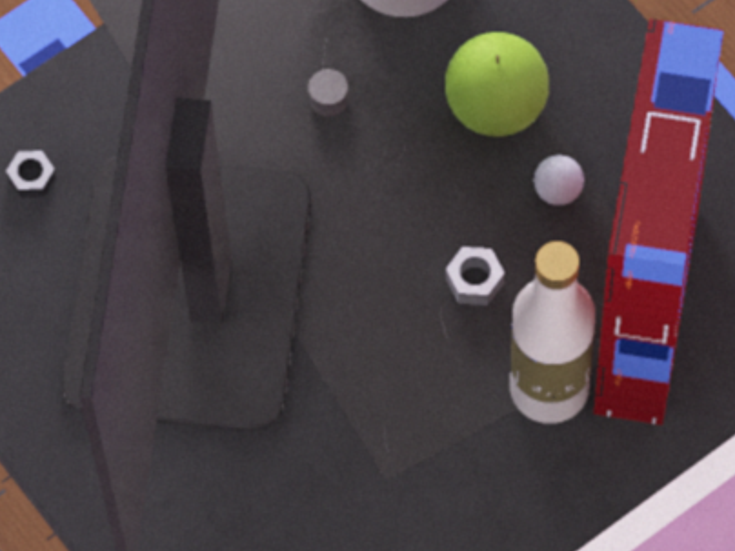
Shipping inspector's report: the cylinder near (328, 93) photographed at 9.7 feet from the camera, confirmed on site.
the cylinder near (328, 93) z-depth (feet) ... 9.7
